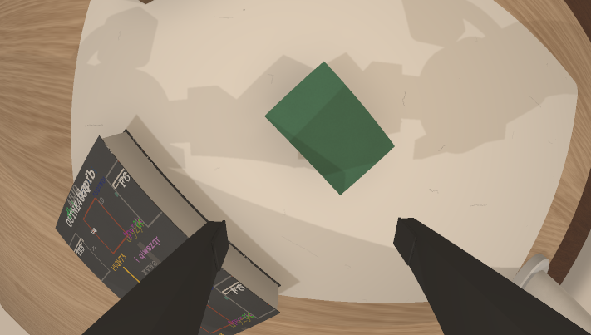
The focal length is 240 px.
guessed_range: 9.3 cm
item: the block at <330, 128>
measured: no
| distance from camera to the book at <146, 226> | 14.3 cm |
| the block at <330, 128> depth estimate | 12.5 cm |
